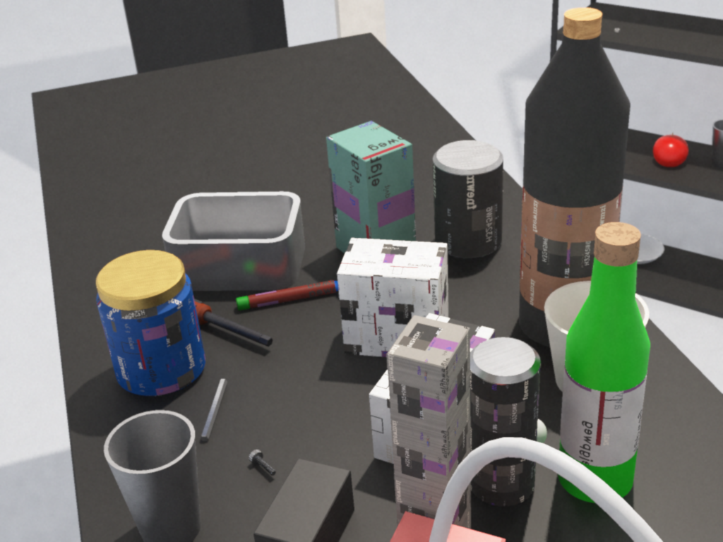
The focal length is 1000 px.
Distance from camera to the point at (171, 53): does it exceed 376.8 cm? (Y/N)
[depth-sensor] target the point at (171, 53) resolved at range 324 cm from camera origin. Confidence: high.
N.

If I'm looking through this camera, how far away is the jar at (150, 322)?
113.5 cm.

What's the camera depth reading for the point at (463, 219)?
136.6 cm.

